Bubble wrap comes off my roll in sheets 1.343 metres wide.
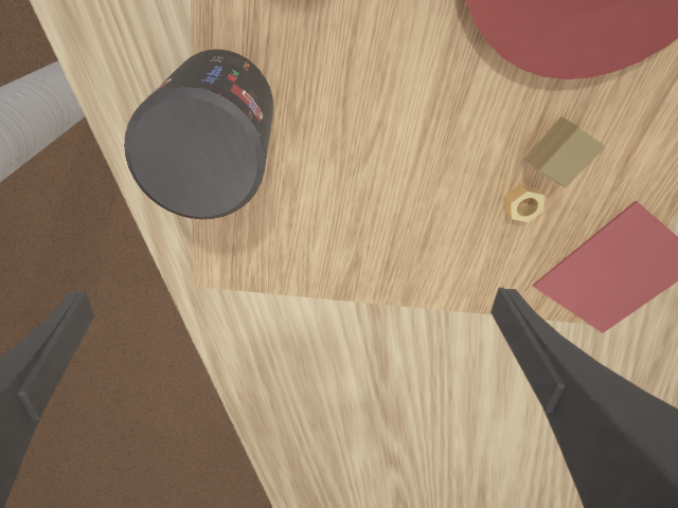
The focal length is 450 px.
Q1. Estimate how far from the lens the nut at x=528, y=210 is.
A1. 0.385 metres

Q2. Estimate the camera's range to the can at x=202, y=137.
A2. 0.223 metres

